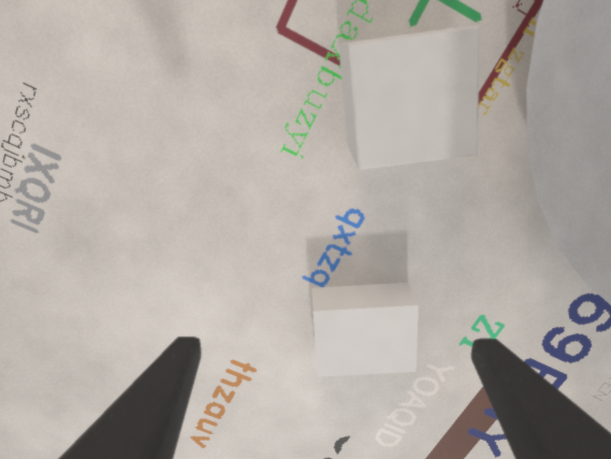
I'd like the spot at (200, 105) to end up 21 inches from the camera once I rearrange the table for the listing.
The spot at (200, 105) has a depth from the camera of 7.1 inches.
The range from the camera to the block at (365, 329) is 7.6 inches.
